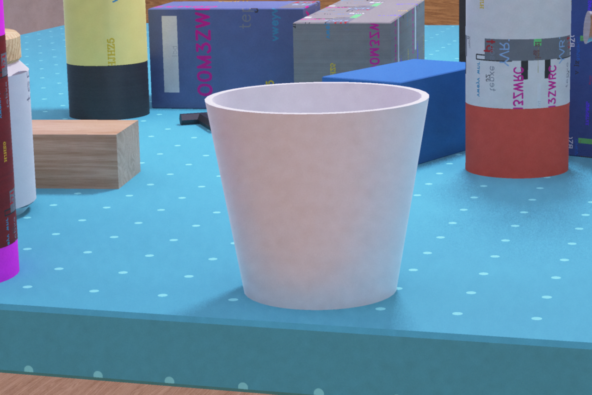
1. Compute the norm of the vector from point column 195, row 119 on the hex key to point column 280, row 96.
About 415 millimetres.
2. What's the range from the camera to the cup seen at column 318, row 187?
About 576 millimetres.
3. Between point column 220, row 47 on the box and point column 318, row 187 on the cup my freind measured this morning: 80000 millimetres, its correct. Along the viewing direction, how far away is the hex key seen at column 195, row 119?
About 1059 millimetres.
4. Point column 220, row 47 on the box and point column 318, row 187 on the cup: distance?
Roughly 559 millimetres. The 80000 millimetres figure must have the wrong number or unit.
